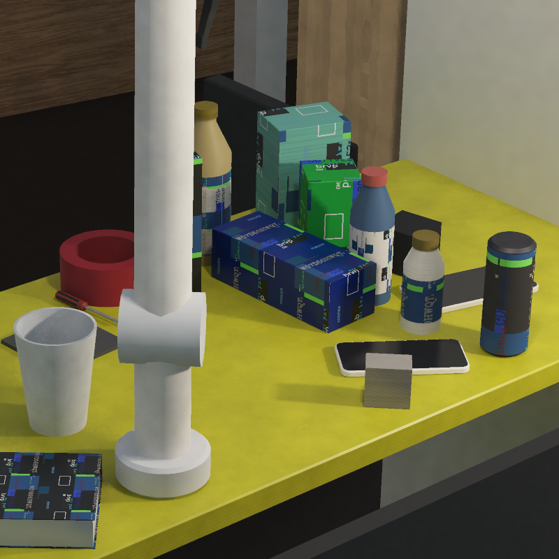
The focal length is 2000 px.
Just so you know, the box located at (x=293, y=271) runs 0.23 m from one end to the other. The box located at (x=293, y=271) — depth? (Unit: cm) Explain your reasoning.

Physical span ≈ 23.0 cm (as stated)
Edge pixels: (211, 235), (374, 308)
Apparent span = √((374 − 211)² + (308 − 235)²) = 179 px
Depth = focal length × physical span ÷ apparent span = 2000 × 23.0 ÷ 179 = 257.0 cm
